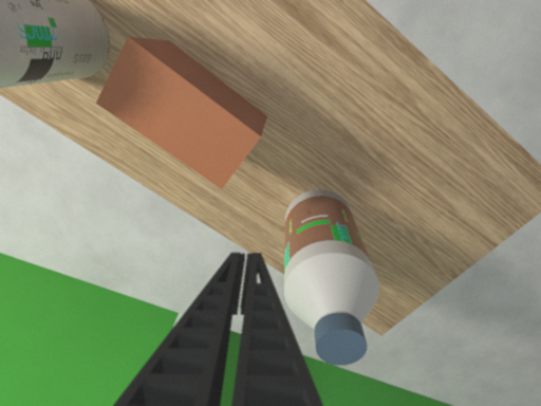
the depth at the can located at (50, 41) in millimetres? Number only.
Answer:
197
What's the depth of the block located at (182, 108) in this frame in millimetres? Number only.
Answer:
211
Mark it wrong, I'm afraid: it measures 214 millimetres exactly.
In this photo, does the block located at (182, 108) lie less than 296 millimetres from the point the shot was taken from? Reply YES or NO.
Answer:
YES
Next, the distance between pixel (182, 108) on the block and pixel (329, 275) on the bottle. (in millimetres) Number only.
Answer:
149
